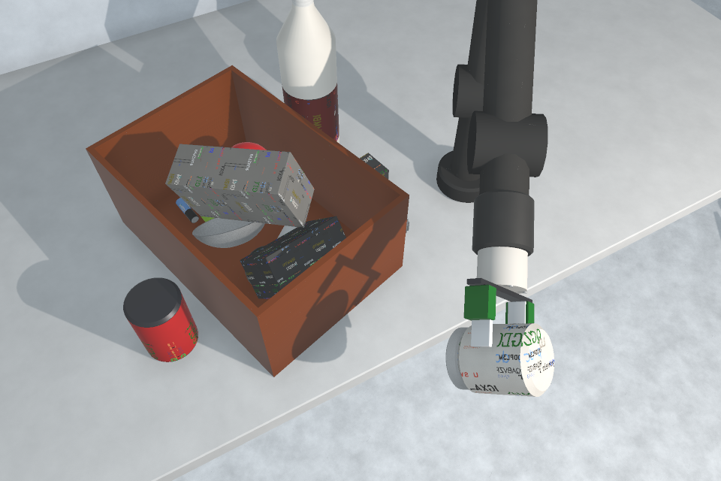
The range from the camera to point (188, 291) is 92.3 centimetres.
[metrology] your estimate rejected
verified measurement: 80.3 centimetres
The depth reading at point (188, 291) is 80.3 centimetres.
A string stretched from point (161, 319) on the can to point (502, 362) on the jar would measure 36.8 centimetres.
